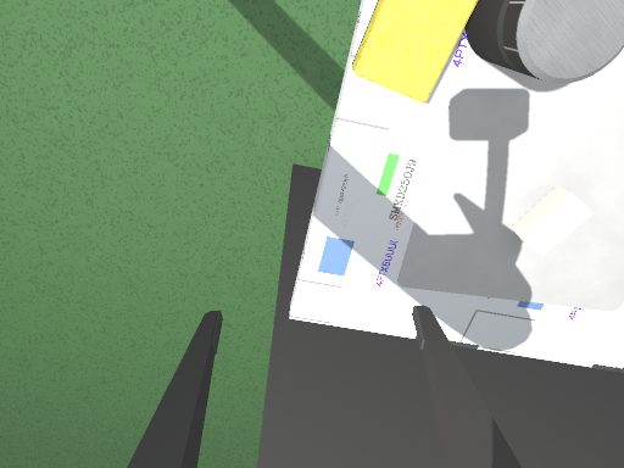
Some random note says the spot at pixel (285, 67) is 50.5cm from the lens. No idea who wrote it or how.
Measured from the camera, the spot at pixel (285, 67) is 113.8cm away.
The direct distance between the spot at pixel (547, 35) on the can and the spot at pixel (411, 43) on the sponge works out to 10.1cm.
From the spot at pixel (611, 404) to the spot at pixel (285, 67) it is 101.9cm.
